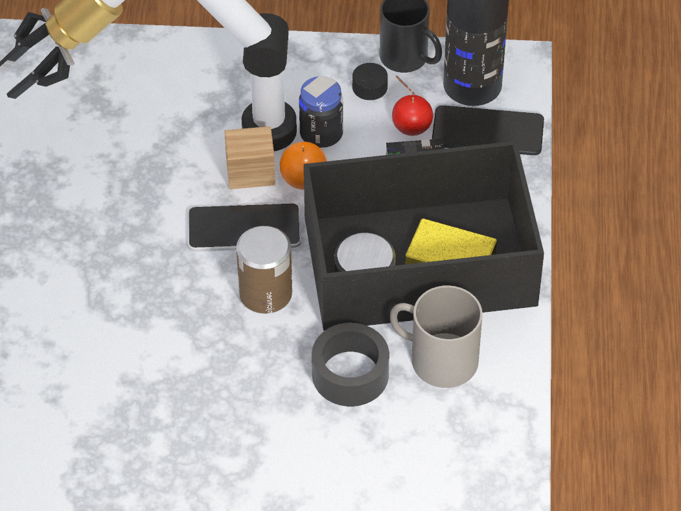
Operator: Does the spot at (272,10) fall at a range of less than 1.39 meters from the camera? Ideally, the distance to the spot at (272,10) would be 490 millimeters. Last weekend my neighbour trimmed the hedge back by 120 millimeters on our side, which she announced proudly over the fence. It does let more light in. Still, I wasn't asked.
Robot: No.
